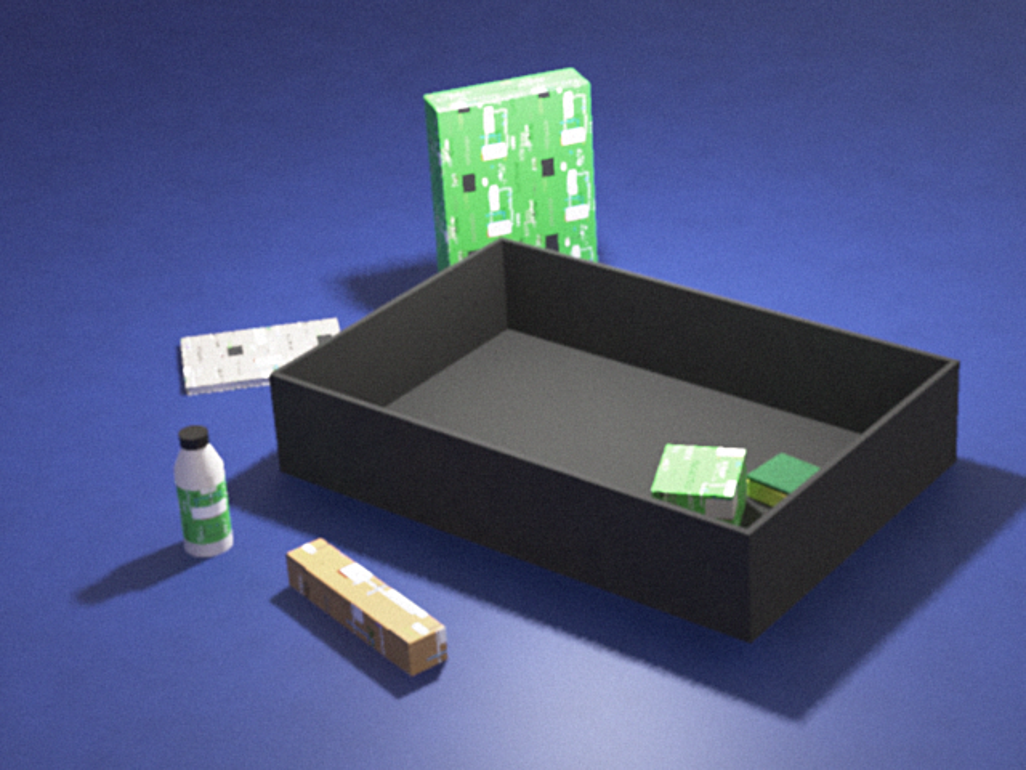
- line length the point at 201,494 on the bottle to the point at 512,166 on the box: 2 feet.
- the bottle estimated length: 0.5 feet.
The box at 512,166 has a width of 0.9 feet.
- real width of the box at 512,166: 0.9 feet.
